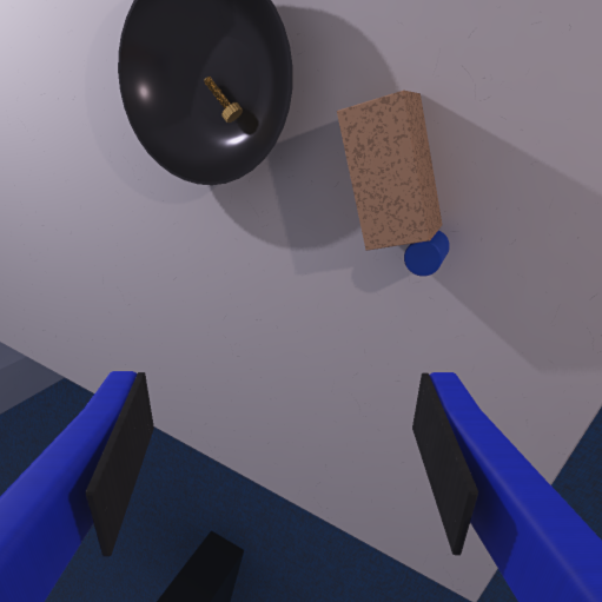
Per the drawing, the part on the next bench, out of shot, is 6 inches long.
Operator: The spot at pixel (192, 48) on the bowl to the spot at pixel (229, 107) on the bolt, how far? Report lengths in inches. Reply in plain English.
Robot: The vector from the spot at pixel (192, 48) on the bowl to the spot at pixel (229, 107) on the bolt has a length of 2.9 inches.
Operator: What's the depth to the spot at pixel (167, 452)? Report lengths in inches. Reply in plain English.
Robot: The camera sees the spot at pixel (167, 452) at a depth of 84.7 inches.
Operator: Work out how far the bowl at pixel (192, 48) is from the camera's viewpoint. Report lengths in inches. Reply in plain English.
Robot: The camera depth at the bowl at pixel (192, 48) is 18.6 inches.
